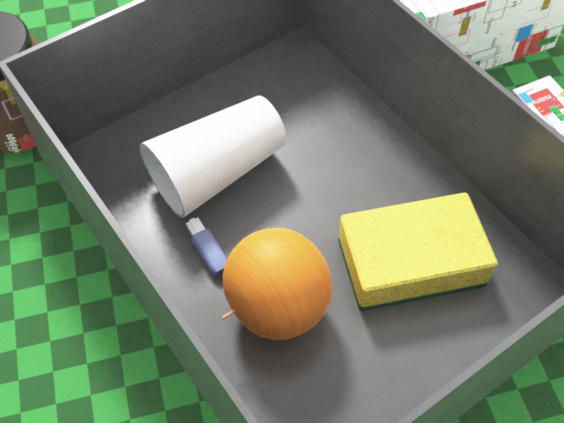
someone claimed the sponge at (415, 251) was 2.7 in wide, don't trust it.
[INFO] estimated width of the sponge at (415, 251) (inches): 3
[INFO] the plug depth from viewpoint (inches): 23.2
